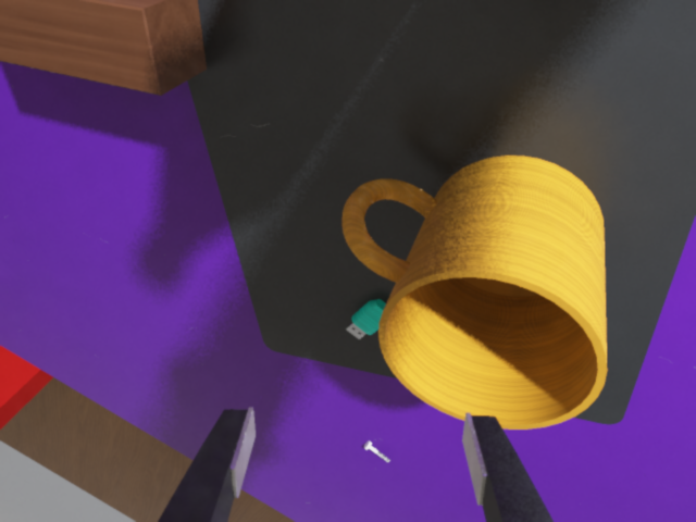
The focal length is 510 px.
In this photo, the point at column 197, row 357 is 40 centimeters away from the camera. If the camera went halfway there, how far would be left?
20 centimeters.
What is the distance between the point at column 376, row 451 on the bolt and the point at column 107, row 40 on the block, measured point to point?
31 centimeters.
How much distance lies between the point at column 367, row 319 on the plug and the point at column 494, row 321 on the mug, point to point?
8 centimeters.
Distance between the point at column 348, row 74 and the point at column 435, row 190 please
6 centimeters.
